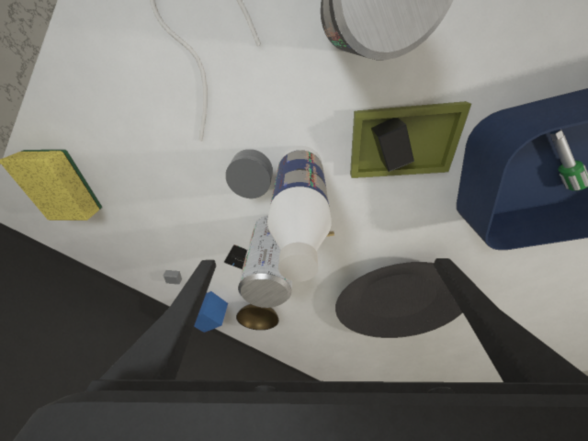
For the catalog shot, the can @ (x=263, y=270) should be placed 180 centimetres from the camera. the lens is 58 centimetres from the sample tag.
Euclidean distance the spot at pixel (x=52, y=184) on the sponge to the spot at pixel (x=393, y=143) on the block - 42 centimetres
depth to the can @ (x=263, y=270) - 27 centimetres
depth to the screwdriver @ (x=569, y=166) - 28 centimetres
